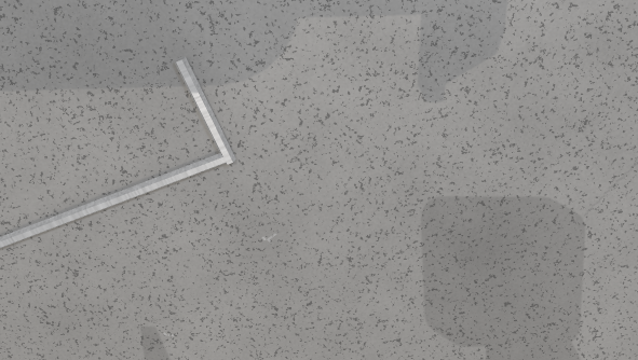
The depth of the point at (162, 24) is 19.1 cm.
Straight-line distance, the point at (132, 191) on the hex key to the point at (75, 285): 3.8 cm.
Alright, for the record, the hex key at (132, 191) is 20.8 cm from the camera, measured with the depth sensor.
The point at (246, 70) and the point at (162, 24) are 2.4 cm apart.
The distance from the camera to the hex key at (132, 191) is 20.8 cm.
